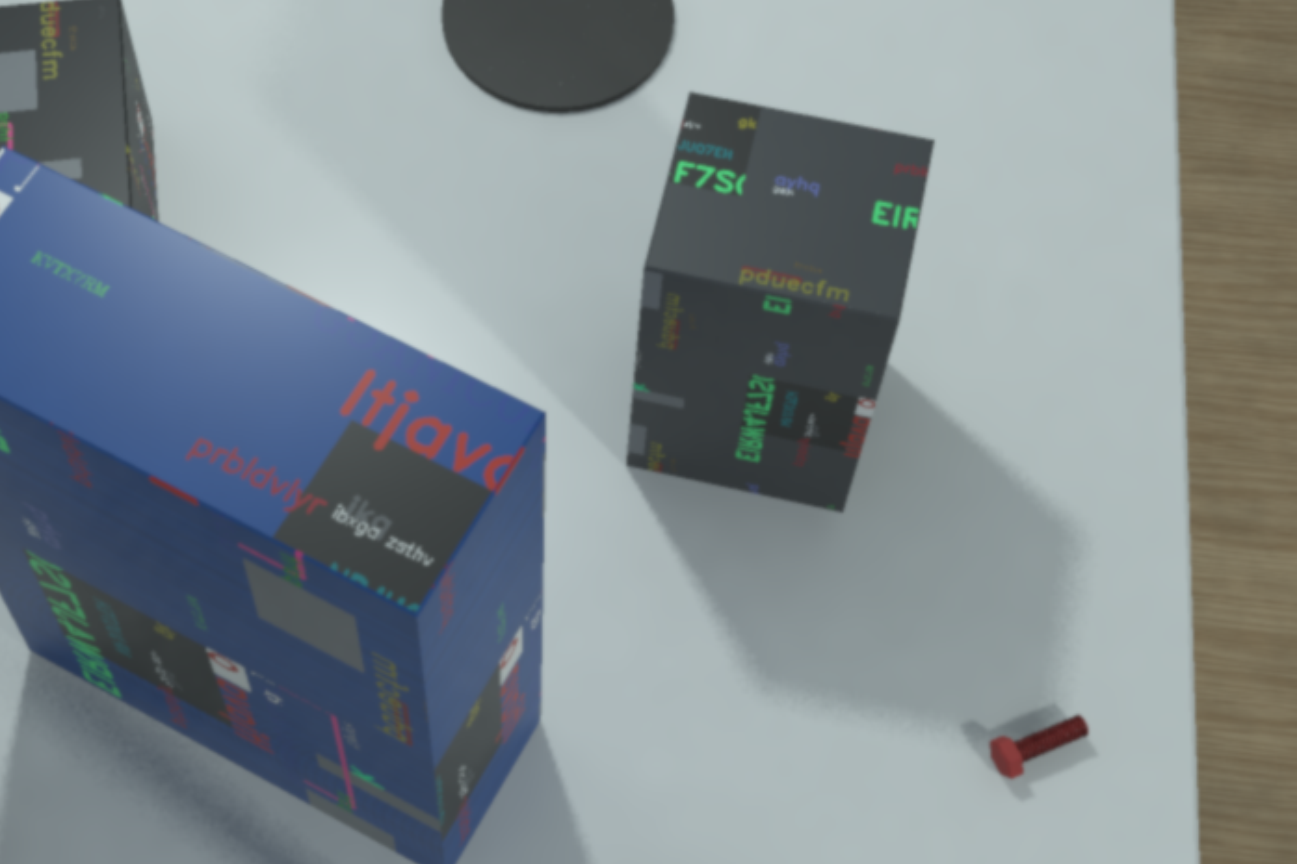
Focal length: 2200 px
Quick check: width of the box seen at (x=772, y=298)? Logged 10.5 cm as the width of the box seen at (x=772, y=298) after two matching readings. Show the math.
Physical size ≈ 10.5 cm (from the question)
There's nothing to calculate: the width is 10.5 cm.
